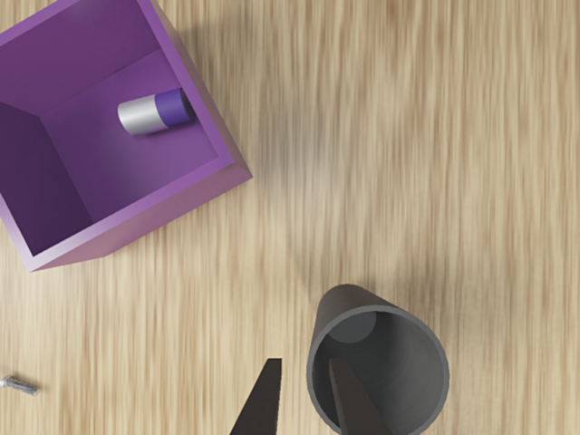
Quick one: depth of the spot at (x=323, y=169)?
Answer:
Estimated at 0.232 meters.
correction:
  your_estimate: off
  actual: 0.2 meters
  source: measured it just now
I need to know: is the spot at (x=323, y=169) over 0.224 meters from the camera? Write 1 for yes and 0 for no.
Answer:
0
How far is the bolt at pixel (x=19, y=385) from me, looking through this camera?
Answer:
Depth: 0.204 meters.
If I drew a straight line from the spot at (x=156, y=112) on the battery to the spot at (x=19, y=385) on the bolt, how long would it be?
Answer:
I get 0.225 meters.
